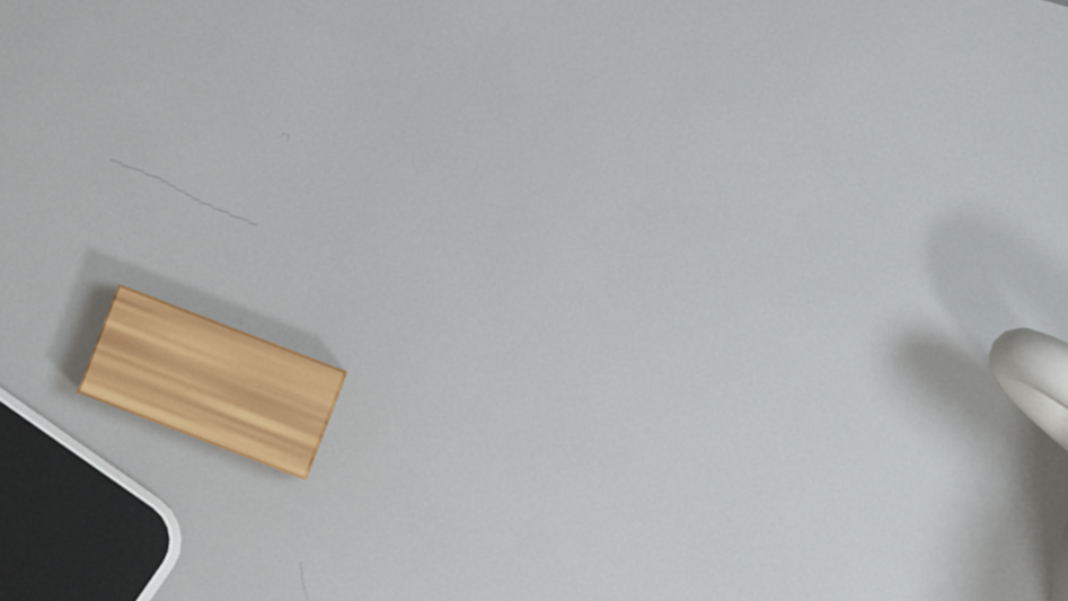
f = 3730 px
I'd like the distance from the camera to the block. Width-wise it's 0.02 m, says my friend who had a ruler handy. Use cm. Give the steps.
Physical size = 2.0 cm (given)
Endpoints: (191, 435), (233, 327)
Size in the image = sqrt((233 - 191)^2 + (435 - 327)^2) = 116 px
Depth = focal length * physical size / size in the image = 3730 * 2.0 / 116 = 64.3 cm
